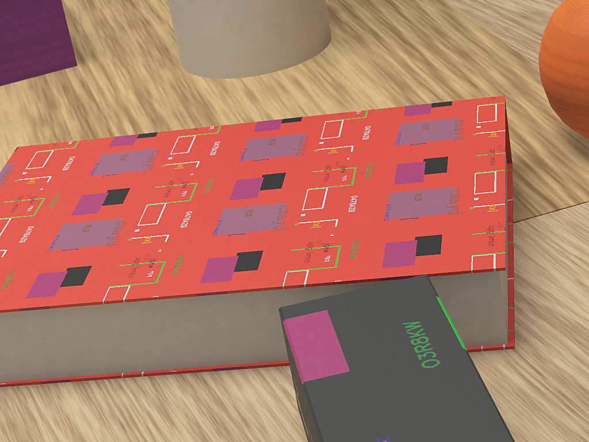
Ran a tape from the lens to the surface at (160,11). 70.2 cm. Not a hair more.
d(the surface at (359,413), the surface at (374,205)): 11.4 cm.
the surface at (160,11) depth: 70.2 cm.
